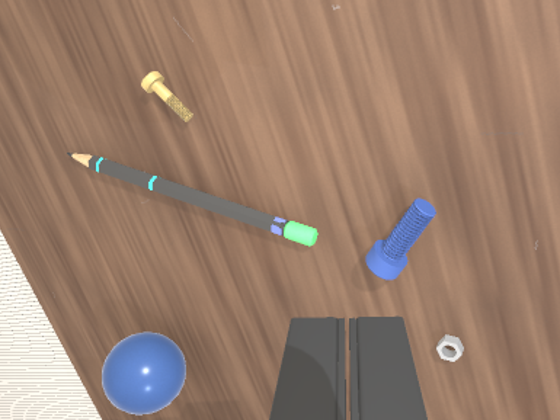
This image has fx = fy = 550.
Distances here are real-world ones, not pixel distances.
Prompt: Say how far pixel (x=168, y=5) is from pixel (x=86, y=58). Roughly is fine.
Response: roughly 2 inches

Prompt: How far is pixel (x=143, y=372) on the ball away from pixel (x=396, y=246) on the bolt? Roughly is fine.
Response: roughly 6 inches

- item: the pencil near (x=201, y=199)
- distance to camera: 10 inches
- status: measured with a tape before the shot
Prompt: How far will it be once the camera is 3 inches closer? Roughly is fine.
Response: 7 inches

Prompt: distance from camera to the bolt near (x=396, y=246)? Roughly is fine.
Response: roughly 8 inches

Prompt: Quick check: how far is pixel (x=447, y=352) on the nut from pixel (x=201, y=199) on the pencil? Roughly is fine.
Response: roughly 5 inches

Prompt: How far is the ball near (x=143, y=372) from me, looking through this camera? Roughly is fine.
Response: roughly 11 inches

